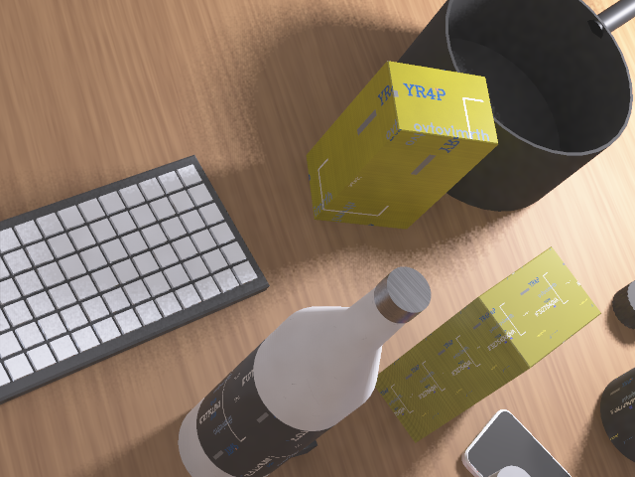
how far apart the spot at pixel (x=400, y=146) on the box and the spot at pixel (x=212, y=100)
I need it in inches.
7.8 inches

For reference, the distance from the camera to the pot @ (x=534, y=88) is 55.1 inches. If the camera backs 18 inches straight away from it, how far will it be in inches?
73.1 inches

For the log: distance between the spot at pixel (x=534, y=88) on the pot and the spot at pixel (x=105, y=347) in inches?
22.6 inches

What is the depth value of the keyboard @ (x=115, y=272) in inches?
42.6 inches

